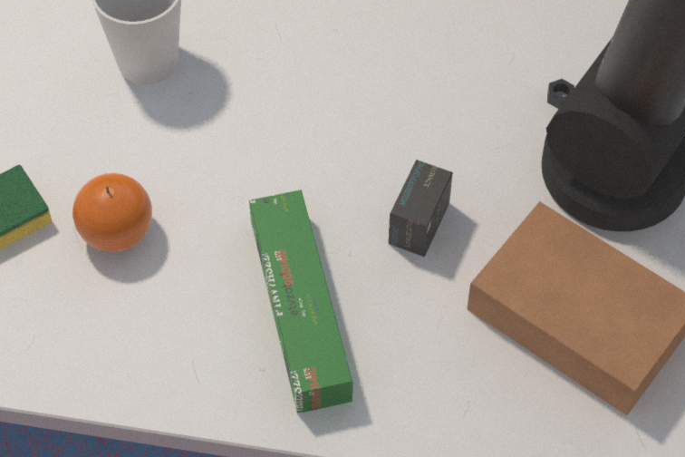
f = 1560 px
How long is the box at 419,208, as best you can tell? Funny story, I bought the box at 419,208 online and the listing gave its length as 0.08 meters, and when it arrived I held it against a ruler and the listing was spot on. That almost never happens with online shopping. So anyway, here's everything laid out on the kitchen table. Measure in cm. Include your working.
Physical span = 8.0 cm (from the question)
No estimate is needed, so the answer is 8.0 cm.
